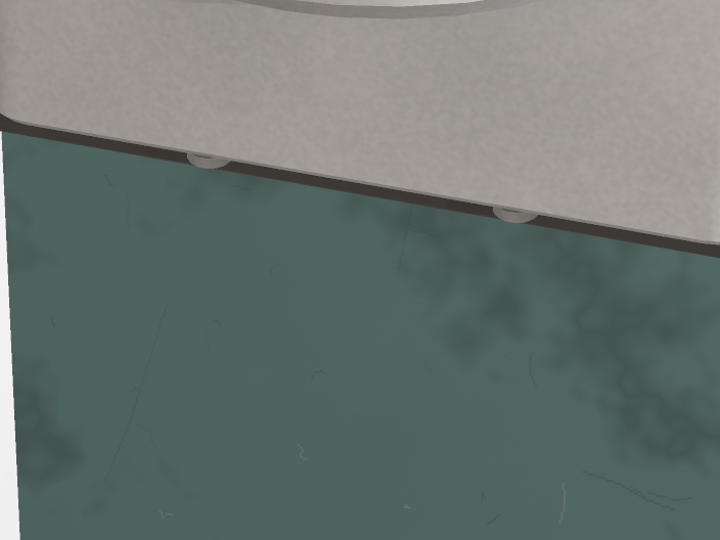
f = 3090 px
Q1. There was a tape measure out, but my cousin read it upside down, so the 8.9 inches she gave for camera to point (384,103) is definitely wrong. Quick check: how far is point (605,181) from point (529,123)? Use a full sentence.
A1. Point (605,181) and point (529,123) are 0.4 inches apart.

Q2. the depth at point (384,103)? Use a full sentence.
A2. Relative to the camera, point (384,103) sits at a depth of 12.4 inches.

